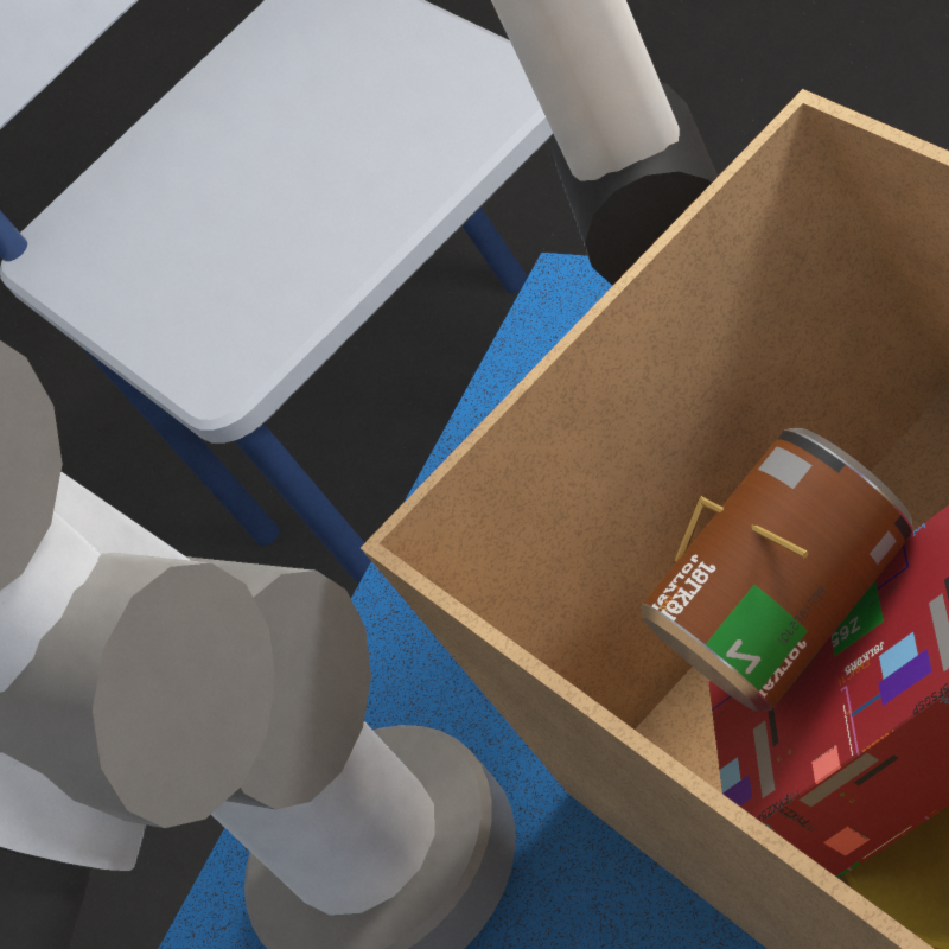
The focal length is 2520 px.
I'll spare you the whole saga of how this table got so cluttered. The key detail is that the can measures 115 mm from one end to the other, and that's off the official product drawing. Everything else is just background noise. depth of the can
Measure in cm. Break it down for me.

True size = 11.5 cm (given)
Edge pixels: (696, 669), (860, 465)
Apparent size = sqrt((860 - 696)^2 + (669 - 465)^2) = 262 px
Distance = focal length * true size / apparent size = 2520 * 11.5 / 262 = 110.6 cm
